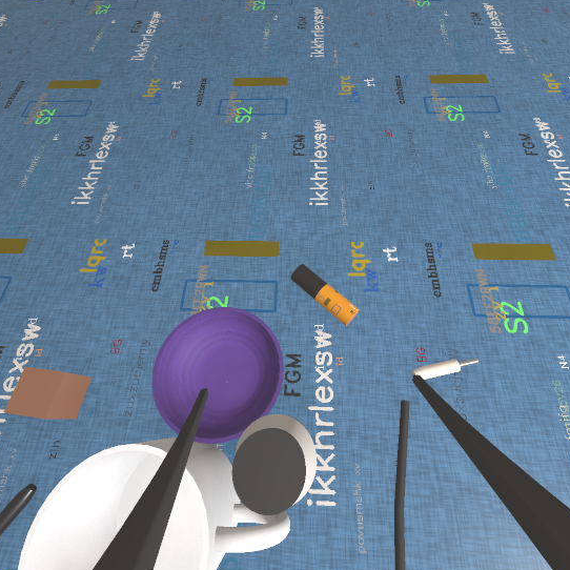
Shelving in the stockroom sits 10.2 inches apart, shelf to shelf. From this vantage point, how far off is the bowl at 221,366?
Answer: 9.9 inches
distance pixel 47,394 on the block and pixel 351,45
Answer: 21.4 inches
